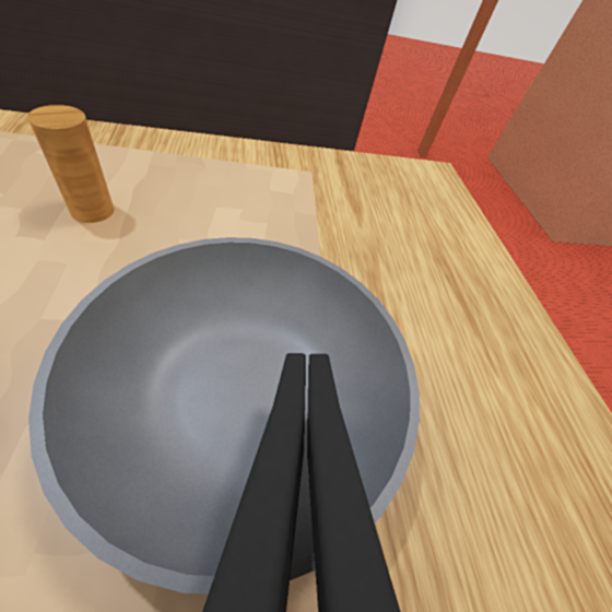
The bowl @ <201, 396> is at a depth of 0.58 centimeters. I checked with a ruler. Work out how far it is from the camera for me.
About 12.3 centimeters, going by the photo. Is 0.58 centimeters a typo?
